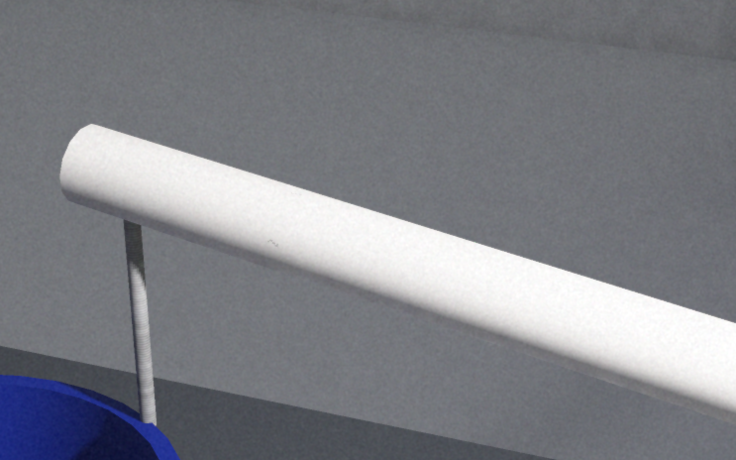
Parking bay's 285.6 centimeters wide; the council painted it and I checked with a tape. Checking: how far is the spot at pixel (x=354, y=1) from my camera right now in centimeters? 402.6
